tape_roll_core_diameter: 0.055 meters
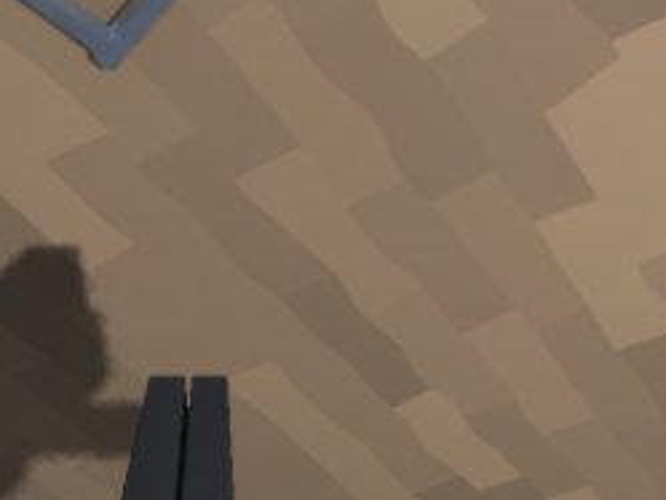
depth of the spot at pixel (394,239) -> 0.222 meters.
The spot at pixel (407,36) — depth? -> 0.185 meters.
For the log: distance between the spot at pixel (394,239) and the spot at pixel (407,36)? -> 0.056 meters.
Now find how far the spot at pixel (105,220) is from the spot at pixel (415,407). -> 0.112 meters.
